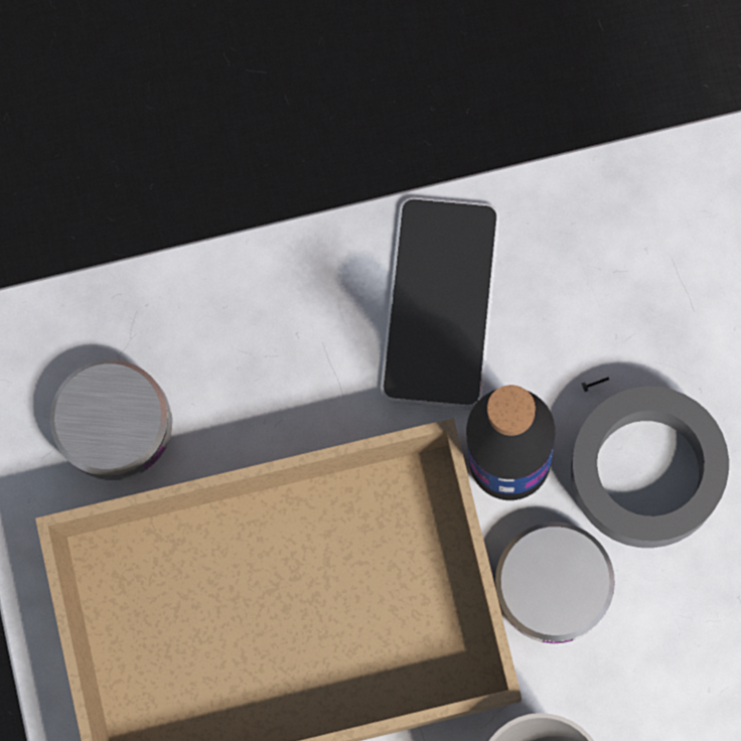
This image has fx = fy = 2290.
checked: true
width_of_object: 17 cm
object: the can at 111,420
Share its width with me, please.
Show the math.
Physical span = 17.0 cm (as stated)
Answer: 17.0 cm
